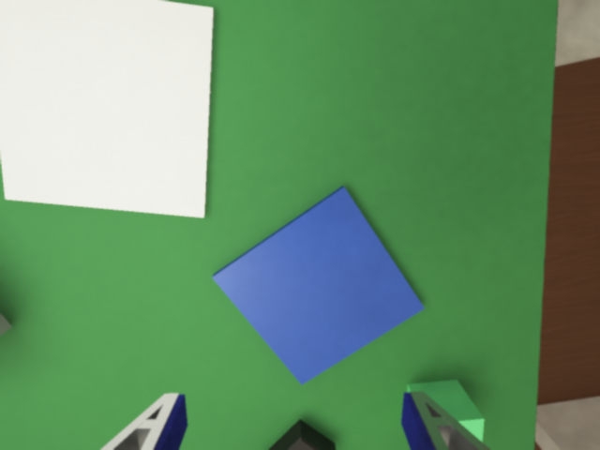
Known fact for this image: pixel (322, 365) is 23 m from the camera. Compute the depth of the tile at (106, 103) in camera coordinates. 18.7 cm
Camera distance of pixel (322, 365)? 23 m can't be right. It looks like about 23.2 cm.
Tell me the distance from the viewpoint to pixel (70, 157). 19.3 cm
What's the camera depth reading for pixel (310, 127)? 19.9 cm
